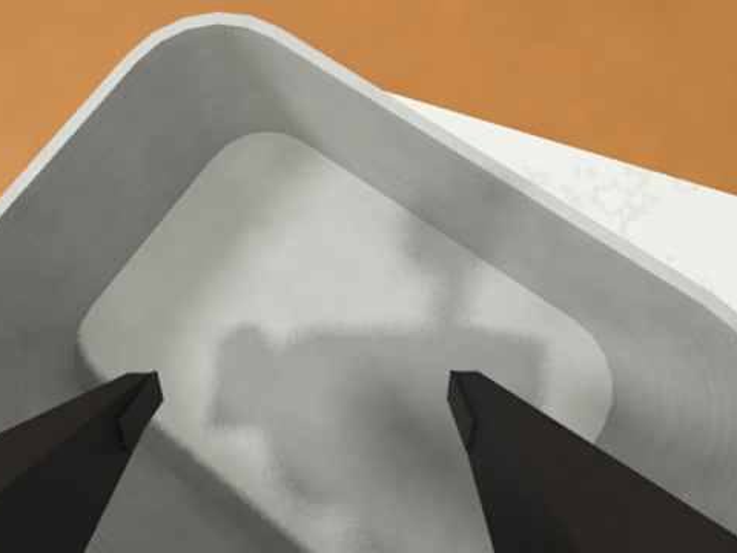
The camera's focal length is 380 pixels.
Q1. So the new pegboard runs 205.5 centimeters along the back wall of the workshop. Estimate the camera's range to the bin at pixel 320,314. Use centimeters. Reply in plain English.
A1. Roughly 19.2 centimeters from the viewpoint.

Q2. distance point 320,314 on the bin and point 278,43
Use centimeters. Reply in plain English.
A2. That's roughly 11.9 centimeters.

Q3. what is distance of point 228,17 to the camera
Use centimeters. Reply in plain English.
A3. Looks like 13.8 centimeters.

